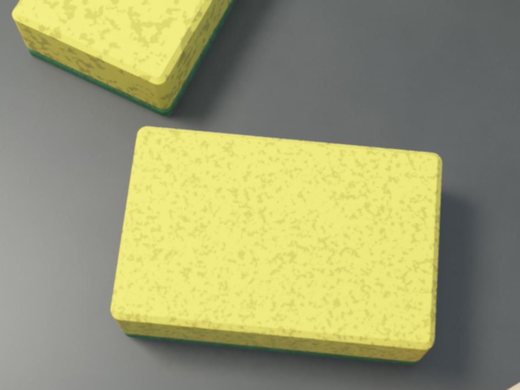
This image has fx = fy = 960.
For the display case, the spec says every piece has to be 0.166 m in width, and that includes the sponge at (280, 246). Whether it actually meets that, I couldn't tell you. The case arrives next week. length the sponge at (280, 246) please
0.11 m

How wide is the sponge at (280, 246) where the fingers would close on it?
0.077 m

